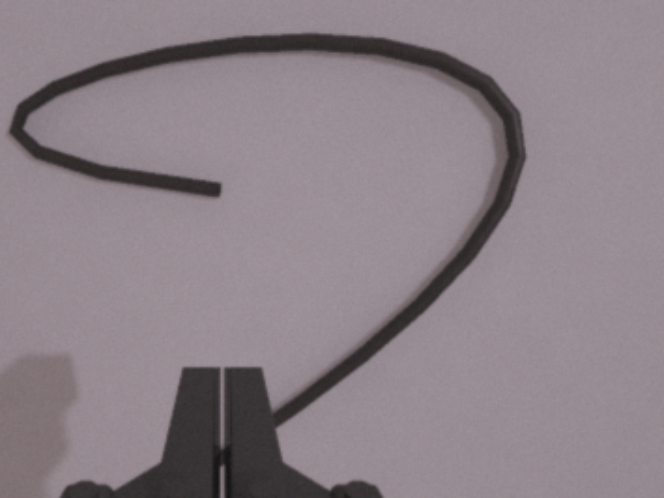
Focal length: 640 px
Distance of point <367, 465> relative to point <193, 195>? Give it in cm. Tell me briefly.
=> Around 12.6 centimeters, point to point.
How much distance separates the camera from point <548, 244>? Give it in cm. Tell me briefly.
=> The camera is 23.6 centimeters from point <548, 244>.
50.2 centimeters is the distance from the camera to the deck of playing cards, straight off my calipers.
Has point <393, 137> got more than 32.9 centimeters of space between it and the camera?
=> No.
